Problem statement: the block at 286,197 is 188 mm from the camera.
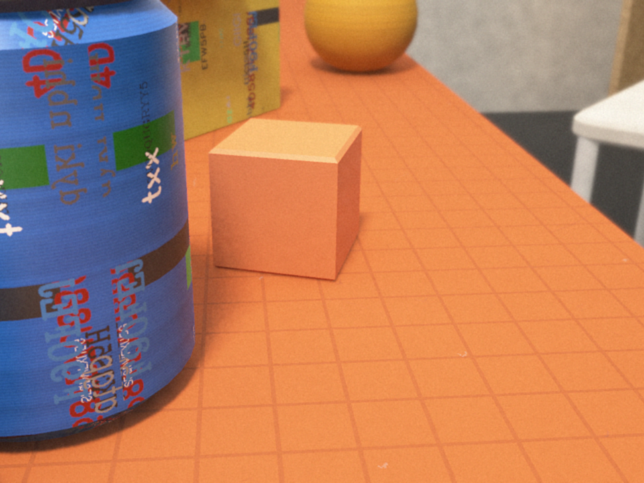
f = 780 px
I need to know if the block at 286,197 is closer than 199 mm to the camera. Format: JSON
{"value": true}
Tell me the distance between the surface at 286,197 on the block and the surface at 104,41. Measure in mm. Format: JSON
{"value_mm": 81}
